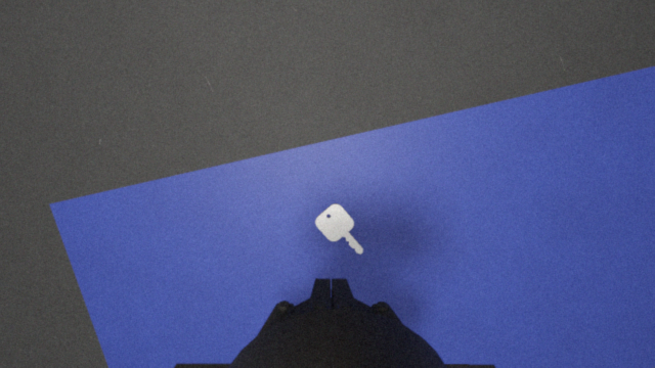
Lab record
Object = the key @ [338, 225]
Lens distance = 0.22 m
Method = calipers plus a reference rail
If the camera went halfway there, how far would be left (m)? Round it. 0.11
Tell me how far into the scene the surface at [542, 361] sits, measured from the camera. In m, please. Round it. 0.24
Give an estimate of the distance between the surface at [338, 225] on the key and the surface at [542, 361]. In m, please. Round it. 0.21
